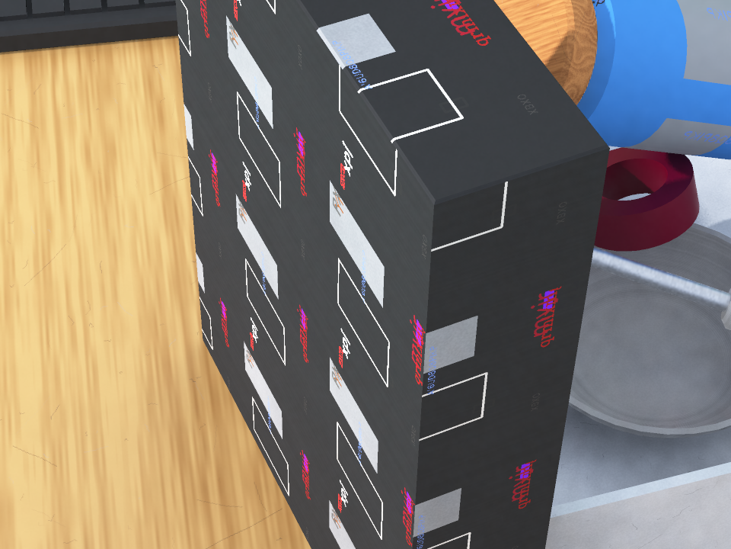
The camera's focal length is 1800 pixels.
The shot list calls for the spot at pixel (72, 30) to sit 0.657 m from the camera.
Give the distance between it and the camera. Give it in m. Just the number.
0.914
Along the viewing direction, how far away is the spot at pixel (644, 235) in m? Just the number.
0.77
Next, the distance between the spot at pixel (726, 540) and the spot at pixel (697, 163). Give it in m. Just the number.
0.235
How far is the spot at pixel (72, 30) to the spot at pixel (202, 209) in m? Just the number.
0.238
